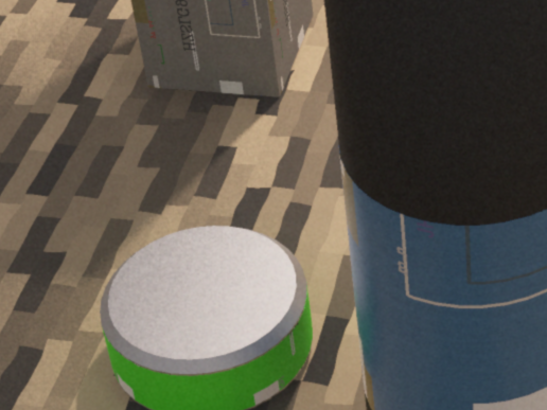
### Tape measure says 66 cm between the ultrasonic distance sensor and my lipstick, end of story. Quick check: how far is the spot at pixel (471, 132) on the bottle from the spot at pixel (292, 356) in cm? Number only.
20.5

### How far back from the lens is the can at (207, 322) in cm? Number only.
62.7

